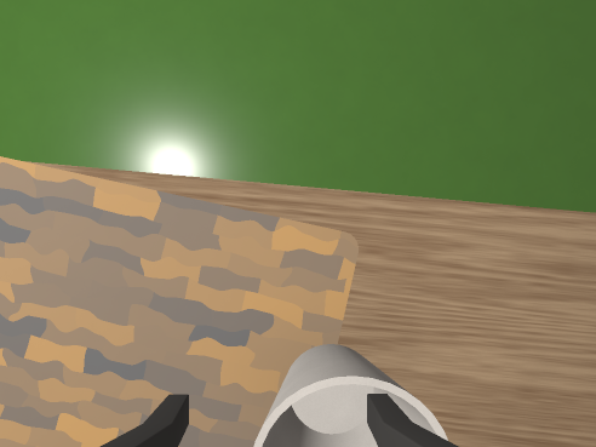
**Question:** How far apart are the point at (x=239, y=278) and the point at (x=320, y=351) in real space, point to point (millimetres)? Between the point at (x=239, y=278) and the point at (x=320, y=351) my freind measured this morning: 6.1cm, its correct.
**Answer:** 61 millimeters

